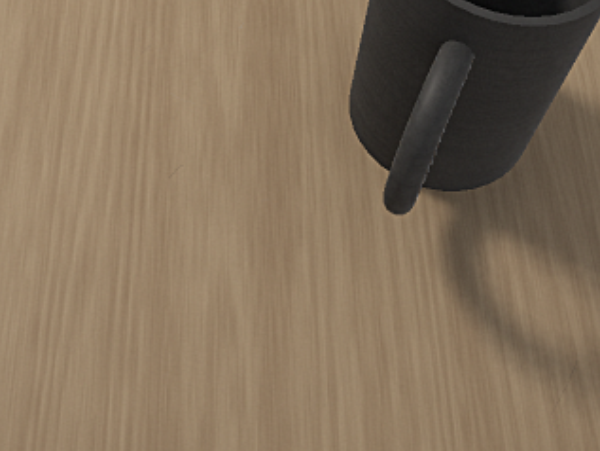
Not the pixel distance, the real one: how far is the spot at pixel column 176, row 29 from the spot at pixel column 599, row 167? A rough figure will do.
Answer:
about 17cm
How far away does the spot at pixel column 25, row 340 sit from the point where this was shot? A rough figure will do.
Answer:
about 26cm
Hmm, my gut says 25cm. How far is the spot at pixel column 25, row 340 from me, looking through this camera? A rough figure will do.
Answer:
about 26cm
